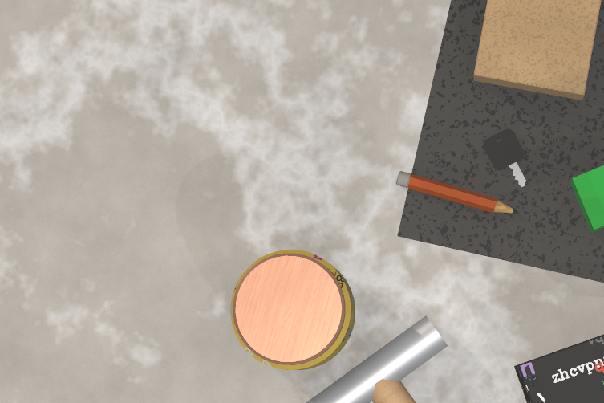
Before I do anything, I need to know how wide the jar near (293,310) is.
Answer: 9 cm
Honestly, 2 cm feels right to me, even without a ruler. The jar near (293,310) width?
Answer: 9 cm
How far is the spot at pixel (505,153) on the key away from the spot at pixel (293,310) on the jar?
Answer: 21 cm
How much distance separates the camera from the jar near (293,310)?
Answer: 169 cm
